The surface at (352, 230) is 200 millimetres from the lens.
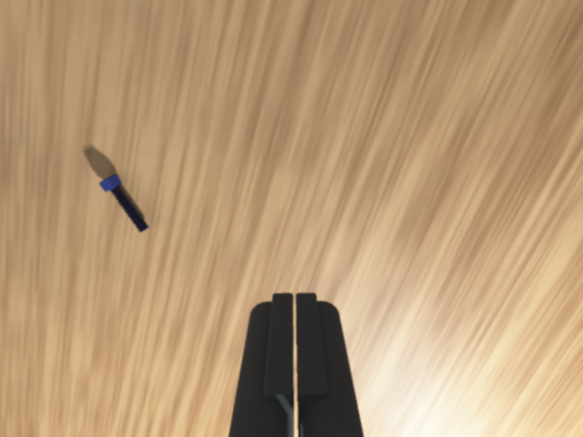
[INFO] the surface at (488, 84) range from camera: 174 millimetres
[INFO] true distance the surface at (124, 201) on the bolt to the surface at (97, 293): 65 millimetres
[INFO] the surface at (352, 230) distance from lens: 200 millimetres
